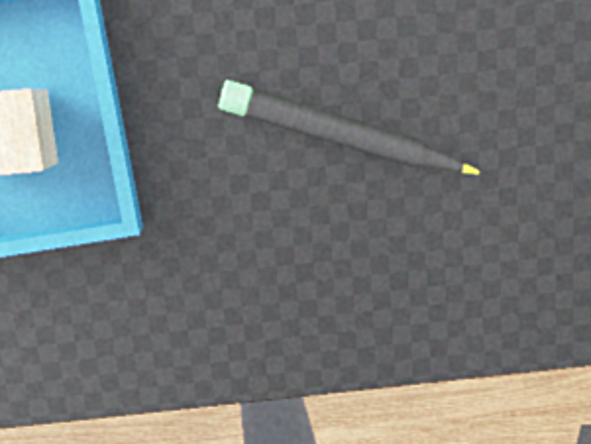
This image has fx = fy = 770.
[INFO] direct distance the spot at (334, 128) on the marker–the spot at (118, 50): 0.118 meters
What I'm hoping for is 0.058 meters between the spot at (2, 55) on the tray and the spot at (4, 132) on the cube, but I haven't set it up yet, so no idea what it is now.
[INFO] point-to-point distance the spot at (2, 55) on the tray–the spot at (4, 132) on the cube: 0.053 meters
